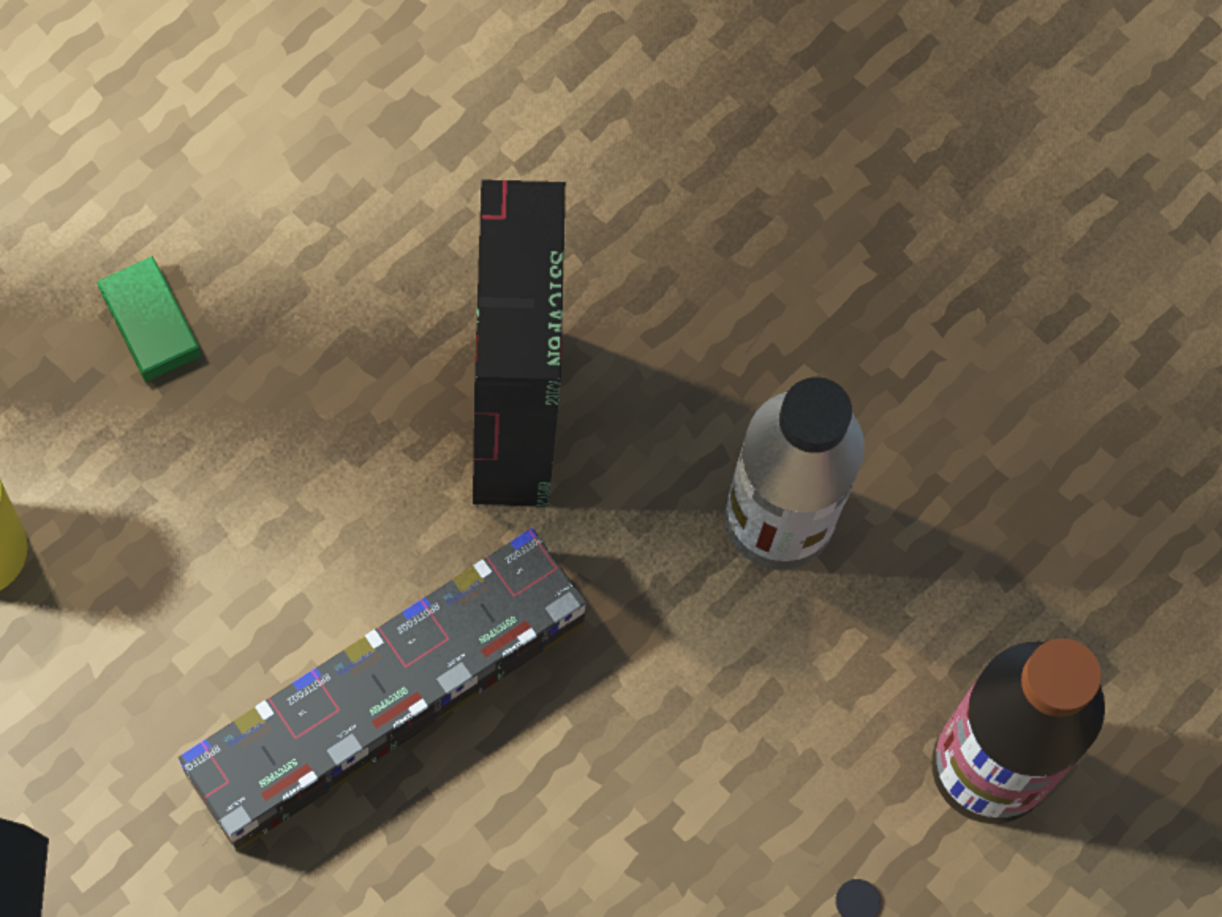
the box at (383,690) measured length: 0.2 metres
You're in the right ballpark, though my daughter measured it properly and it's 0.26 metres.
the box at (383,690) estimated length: 0.26 metres
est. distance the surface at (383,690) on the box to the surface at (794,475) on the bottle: 0.28 metres
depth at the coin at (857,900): 1.81 metres
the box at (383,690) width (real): 0.07 metres
